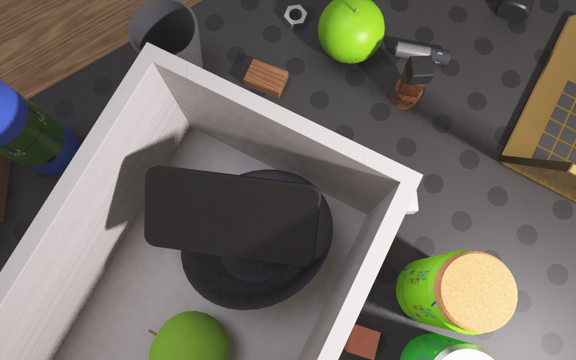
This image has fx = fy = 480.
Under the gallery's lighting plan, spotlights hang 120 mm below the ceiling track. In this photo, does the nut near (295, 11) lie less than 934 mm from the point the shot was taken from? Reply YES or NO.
YES.
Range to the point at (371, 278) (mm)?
The point at (371, 278) sits about 367 mm away.
